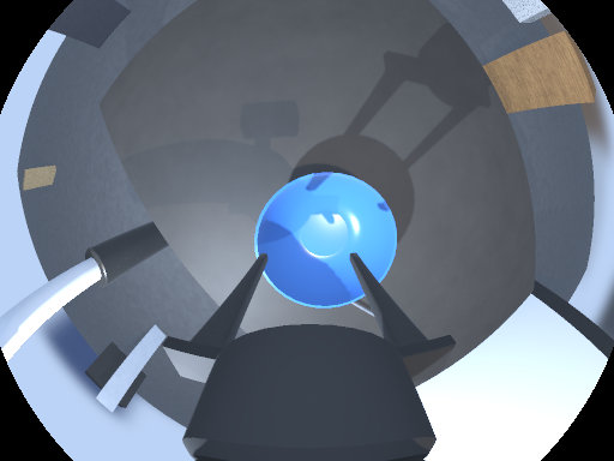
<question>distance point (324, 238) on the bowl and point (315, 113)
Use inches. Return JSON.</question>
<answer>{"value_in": 5.9}</answer>
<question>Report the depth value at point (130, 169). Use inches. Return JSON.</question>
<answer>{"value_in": 8.8}</answer>
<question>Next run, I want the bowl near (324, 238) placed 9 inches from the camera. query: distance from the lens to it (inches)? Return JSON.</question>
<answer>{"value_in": 9.6}</answer>
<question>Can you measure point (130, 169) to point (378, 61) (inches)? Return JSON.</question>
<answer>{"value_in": 15.2}</answer>
